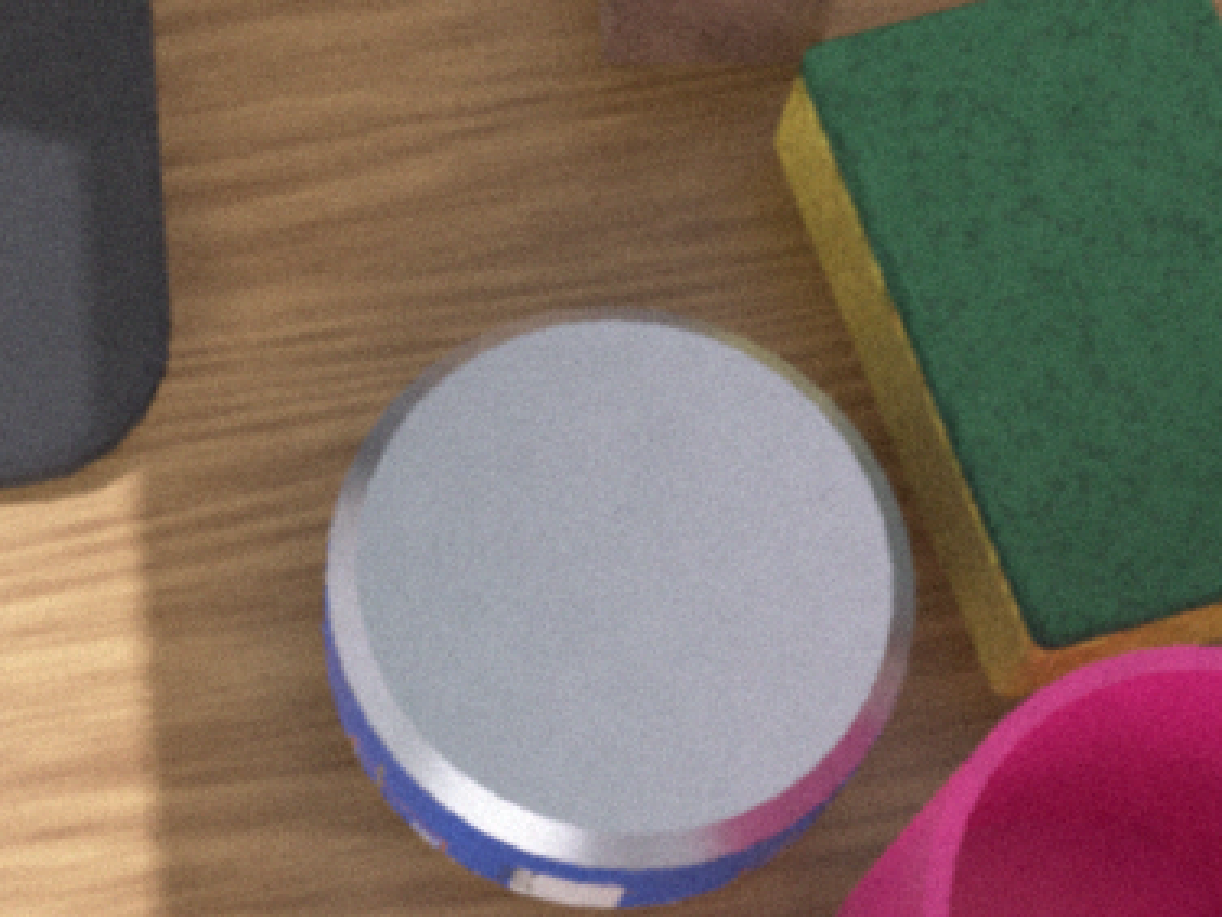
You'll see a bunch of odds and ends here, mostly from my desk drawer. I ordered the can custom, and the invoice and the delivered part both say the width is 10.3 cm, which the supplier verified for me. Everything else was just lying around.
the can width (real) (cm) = 10.3
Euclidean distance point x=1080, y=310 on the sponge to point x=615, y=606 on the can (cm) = 10.6
